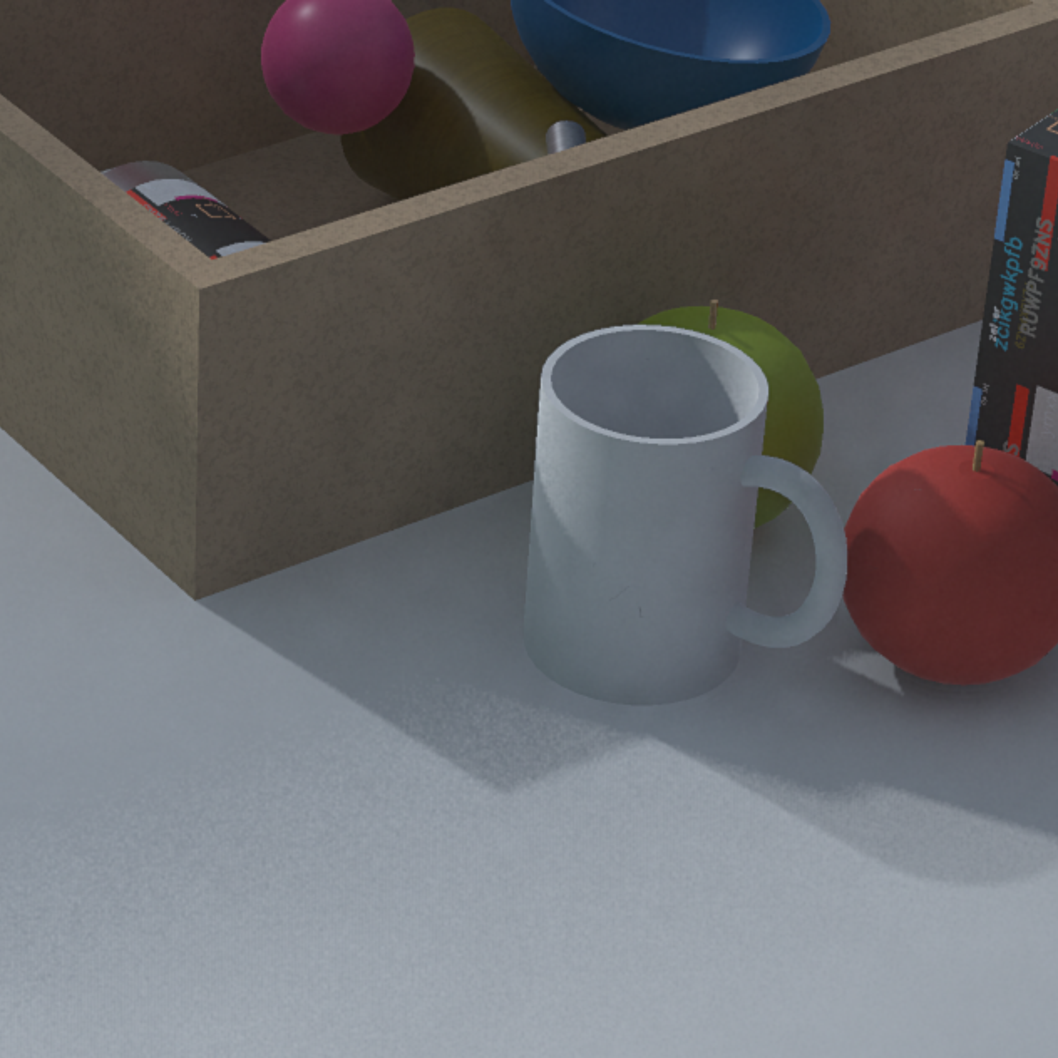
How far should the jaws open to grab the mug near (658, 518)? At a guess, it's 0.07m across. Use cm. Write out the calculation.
Distance: about 129.9 cm
Endpoints: (533, 507), (842, 529)
Span in pixels = sqrt((842 - 533)^2 + (529 - 507)^2) = 310 px
Focal length: about 4130 px
Physical span = distance * span in pixels / focal length = 129.9 * 310 / 4130 = 9.8 cm
